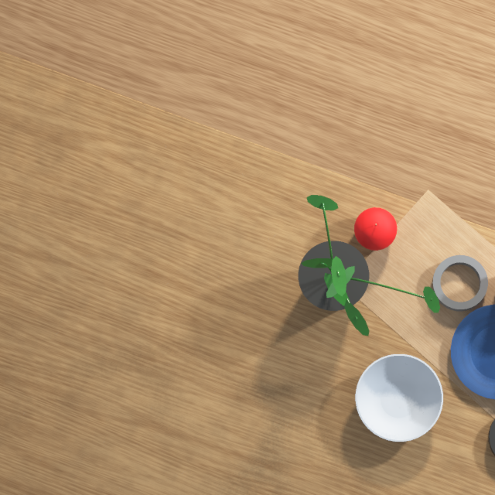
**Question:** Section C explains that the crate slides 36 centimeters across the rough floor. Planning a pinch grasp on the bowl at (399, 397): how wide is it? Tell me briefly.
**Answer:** In reality, the bowl at (399, 397) is 16 centimeters wide.

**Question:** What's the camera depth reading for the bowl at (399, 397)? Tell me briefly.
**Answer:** Seen from the camera, the bowl at (399, 397) lies at a depth of 321 centimeters.

